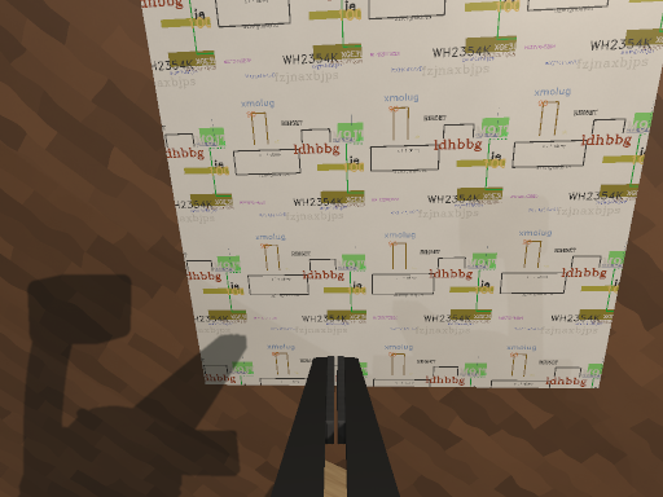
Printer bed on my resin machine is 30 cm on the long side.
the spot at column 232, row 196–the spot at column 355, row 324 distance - 8.9 cm
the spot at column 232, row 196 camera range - 22.3 cm
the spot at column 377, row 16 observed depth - 19.1 cm
